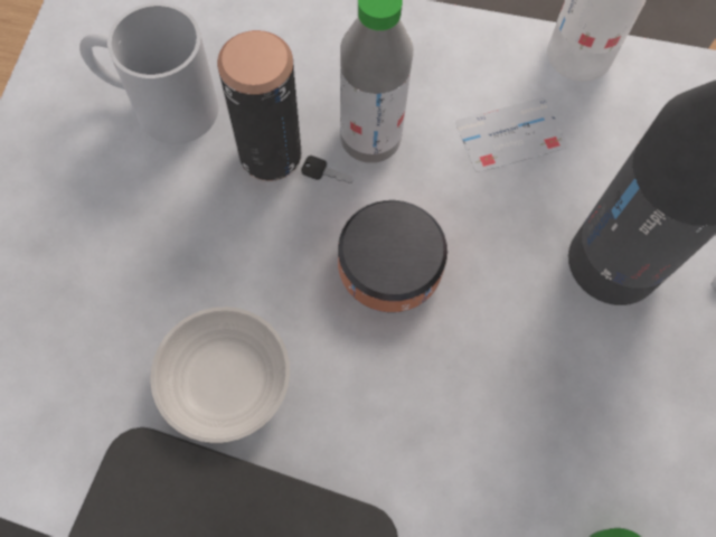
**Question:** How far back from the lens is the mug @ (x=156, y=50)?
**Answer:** Roughly 644 millimetres.

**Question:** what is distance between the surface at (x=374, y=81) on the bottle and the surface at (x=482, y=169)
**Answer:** The distance is about 151 millimetres.

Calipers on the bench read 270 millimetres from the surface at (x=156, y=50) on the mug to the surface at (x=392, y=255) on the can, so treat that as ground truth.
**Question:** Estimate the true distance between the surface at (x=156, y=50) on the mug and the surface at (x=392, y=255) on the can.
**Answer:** It's 270 millimetres.

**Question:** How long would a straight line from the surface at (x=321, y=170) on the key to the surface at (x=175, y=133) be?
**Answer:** It comes to 128 millimetres.

